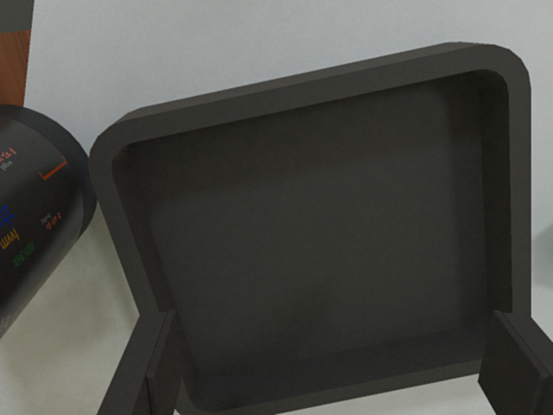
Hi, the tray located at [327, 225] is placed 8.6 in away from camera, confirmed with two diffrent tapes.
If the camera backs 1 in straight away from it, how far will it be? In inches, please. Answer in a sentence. It works out to 9.6 in.
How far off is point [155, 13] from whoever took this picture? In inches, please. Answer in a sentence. The depth is 7.3 in.
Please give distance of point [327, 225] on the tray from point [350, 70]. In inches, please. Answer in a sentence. I get 2.9 in.
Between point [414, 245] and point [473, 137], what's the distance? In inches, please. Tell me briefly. 2.2 in
